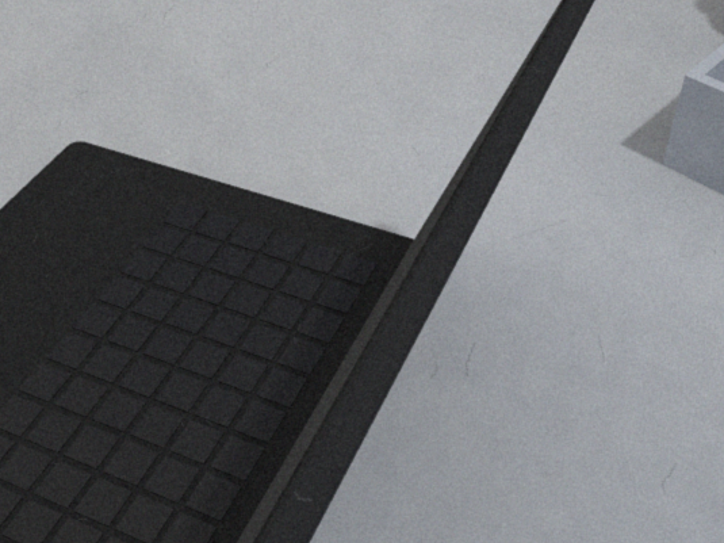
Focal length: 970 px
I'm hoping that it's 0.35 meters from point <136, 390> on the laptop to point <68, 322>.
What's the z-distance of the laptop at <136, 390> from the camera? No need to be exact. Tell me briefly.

Approximately 0.42 meters.

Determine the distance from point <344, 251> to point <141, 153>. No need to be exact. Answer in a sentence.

That's roughly 0.15 meters.

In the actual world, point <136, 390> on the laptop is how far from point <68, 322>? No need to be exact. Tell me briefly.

Roughly 0.05 meters in a straight line.

